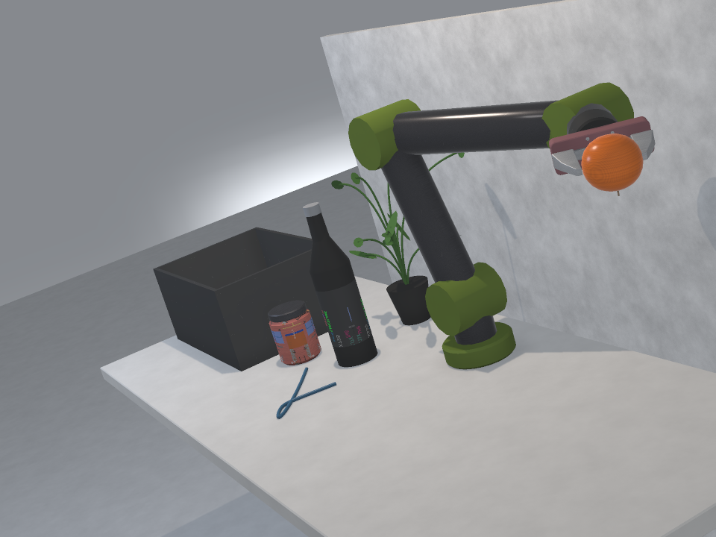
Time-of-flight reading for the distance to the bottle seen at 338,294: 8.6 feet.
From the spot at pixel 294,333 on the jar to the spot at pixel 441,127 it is 2.2 feet.
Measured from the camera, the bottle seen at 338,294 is 8.6 feet away.
